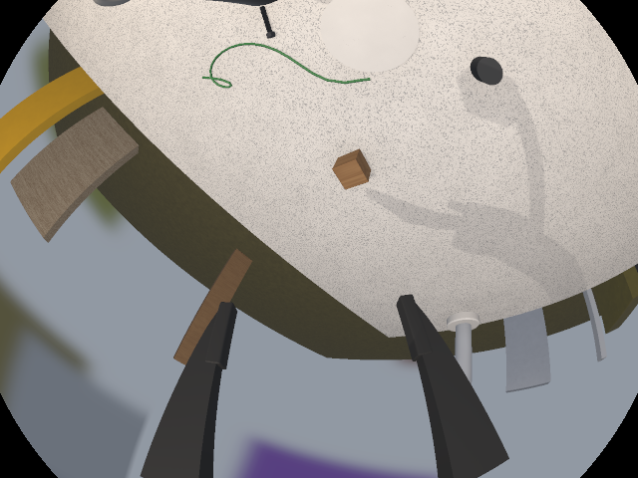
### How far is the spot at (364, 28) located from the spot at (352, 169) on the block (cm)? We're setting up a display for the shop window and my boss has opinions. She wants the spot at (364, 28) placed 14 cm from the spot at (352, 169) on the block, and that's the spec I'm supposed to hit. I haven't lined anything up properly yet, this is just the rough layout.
15.6

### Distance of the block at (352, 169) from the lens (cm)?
23.5

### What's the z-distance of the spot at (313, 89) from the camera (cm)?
20.4

